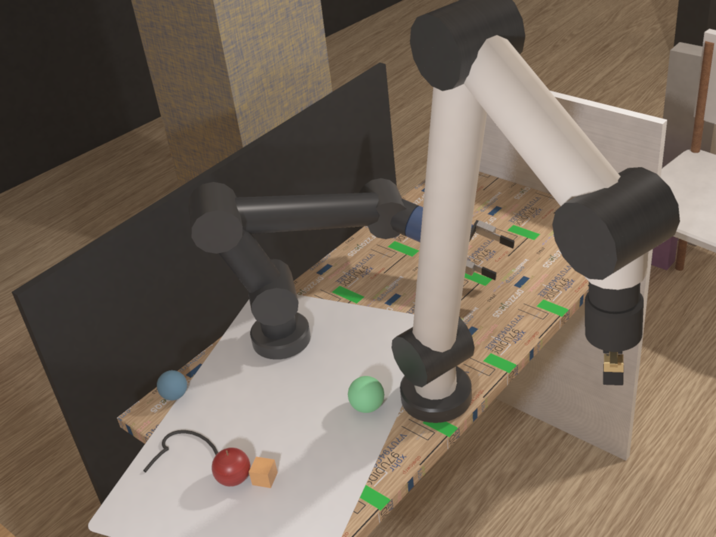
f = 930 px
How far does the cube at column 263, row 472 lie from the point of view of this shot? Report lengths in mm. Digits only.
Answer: 1558
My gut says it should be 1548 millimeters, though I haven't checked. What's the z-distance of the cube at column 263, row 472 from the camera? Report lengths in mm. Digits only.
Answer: 1558
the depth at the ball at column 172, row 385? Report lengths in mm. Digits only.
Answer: 1732
